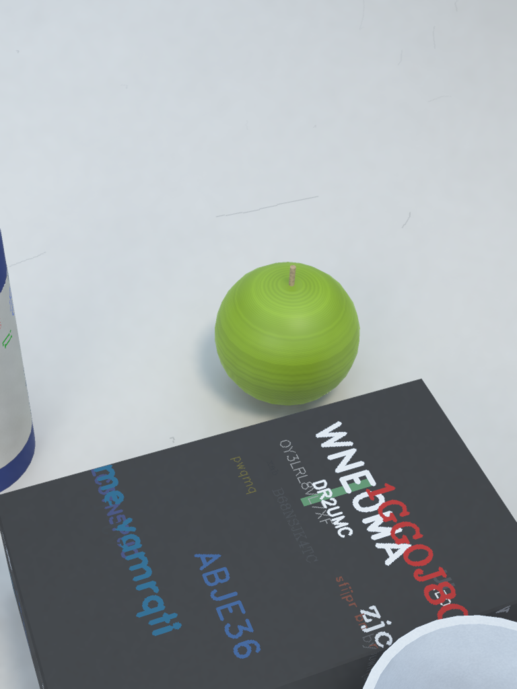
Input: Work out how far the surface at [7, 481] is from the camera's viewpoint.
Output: 0.463 m
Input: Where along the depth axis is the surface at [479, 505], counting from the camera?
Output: 0.392 m
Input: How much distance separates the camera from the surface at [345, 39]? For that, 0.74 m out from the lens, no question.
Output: 0.74 m
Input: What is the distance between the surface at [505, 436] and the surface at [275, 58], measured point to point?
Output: 0.335 m
